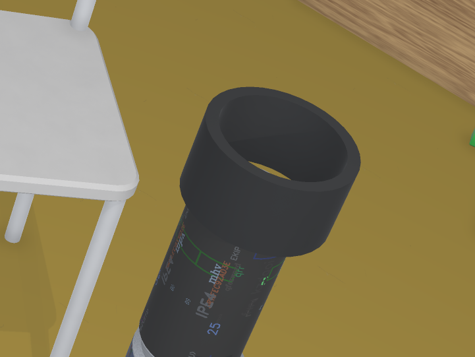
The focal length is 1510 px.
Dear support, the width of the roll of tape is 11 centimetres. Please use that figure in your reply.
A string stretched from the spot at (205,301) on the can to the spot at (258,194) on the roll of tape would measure 12.1 centimetres.
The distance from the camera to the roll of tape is 99.8 centimetres.
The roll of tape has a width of 11 centimetres.
